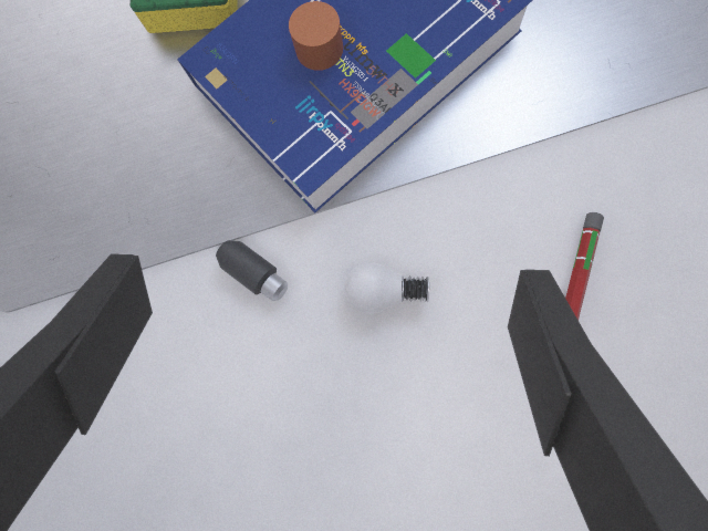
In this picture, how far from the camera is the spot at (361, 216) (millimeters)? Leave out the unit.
373

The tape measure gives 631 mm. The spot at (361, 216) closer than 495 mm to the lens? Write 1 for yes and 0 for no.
0

